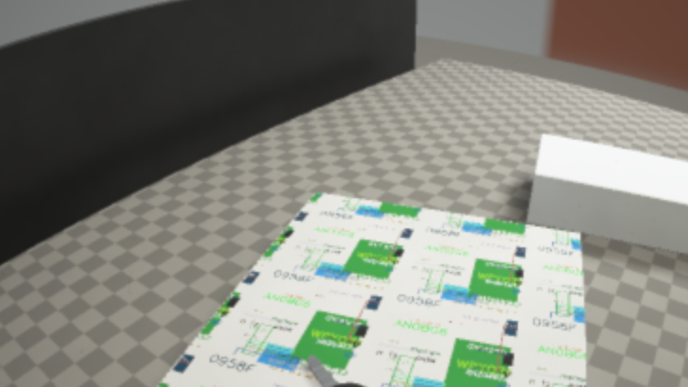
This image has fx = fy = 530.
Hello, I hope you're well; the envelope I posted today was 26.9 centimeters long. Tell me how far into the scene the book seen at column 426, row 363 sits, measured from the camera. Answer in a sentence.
The camera is 19.5 centimeters from the book seen at column 426, row 363.
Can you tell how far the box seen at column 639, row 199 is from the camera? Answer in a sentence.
That's 29 centimeters.
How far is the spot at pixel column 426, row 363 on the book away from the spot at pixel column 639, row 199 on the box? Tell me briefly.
Around 18.7 centimeters.
